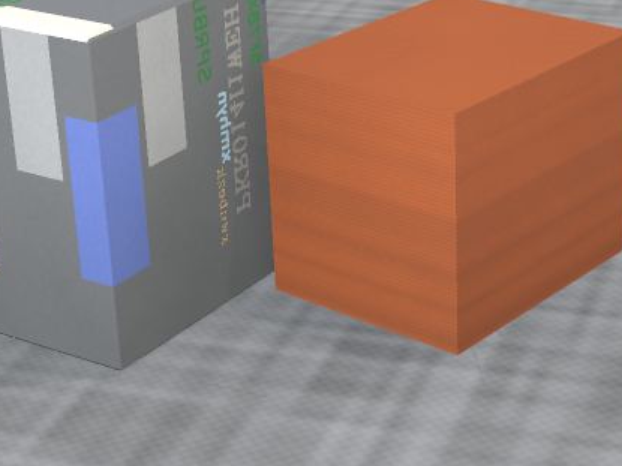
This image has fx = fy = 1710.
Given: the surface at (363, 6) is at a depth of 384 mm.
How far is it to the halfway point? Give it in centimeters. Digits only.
19.2
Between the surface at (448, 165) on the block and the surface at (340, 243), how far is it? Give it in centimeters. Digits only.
2.6
